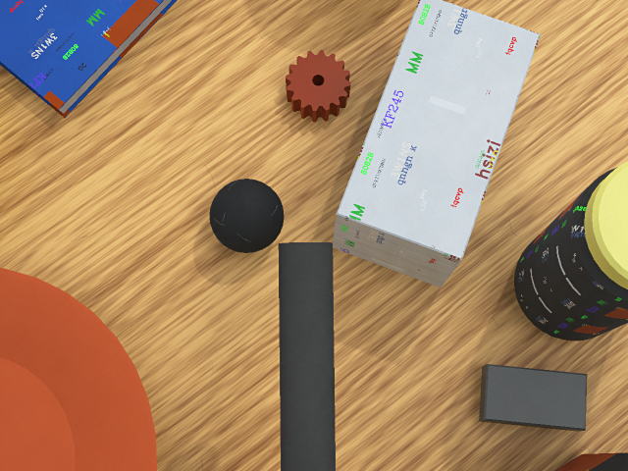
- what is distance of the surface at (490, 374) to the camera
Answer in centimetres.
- The distance between the lens and the surface at (490, 374) is 48.4 cm.
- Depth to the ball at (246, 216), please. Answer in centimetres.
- The ball at (246, 216) sits 47.9 cm from the camera.
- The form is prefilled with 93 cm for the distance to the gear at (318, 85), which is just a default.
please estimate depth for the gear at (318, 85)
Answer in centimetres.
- In camera coordinates, the gear at (318, 85) has a depth of 53.6 cm.
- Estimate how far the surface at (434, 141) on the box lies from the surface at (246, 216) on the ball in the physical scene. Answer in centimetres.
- The straight-line distance between the surface at (246, 216) on the ball and the surface at (434, 141) on the box is 10.3 cm.
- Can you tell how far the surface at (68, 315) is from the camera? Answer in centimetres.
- Measured from the camera, the surface at (68, 315) is 48.8 cm away.
